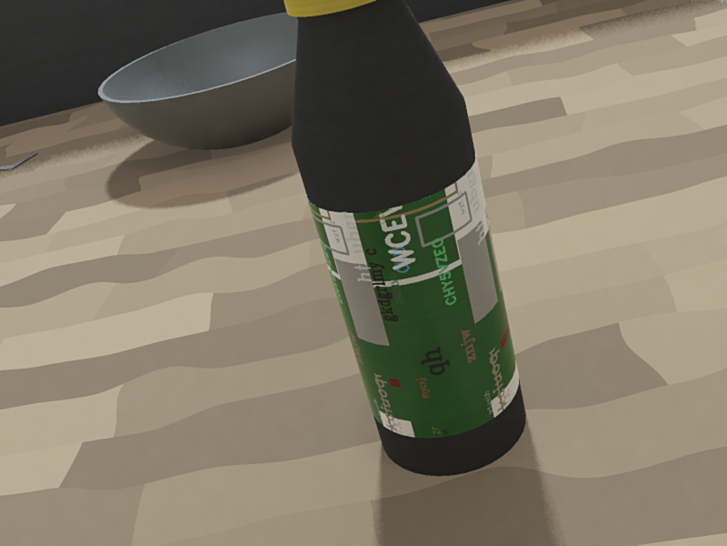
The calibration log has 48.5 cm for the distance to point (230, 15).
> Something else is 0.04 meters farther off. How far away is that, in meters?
0.525
